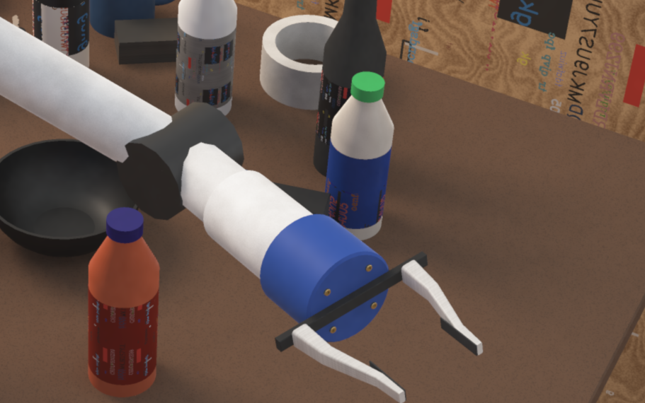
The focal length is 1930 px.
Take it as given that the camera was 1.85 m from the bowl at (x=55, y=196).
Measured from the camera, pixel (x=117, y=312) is 1.6 m away.
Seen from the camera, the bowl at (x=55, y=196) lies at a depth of 1.85 m.
